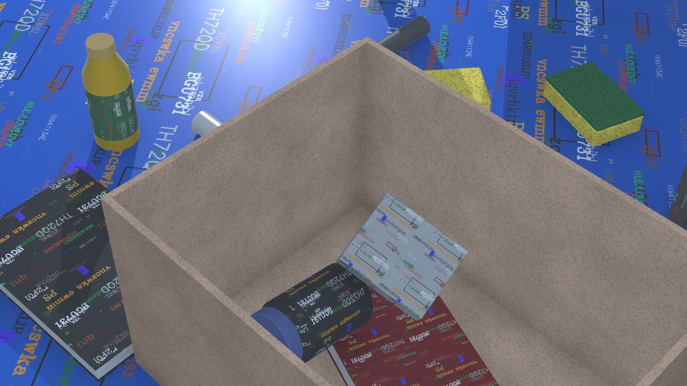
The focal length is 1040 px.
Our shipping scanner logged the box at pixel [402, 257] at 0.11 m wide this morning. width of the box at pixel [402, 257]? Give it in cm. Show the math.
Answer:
Physical size = 11.0 cm (your figure)
There's nothing to calculate: the width is 11.0 cm.
